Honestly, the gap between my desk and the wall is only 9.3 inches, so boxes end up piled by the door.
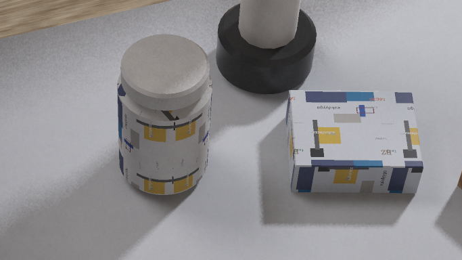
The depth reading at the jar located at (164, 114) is 30.5 inches.
